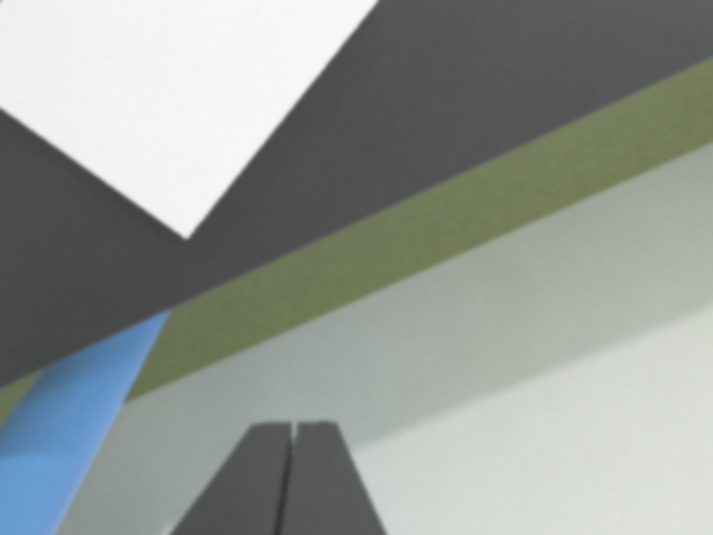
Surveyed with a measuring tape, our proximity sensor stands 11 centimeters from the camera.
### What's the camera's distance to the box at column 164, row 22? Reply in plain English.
Approximately 36.9 centimeters.

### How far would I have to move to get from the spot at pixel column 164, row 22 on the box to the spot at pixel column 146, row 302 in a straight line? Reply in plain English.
About 18.6 centimeters apart.

